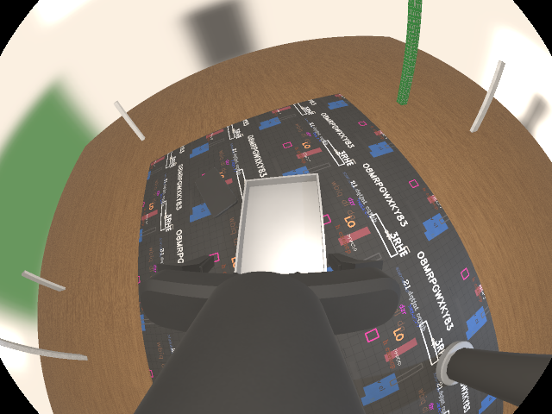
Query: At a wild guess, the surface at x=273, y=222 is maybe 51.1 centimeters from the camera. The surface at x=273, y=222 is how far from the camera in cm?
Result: 39.5 centimeters
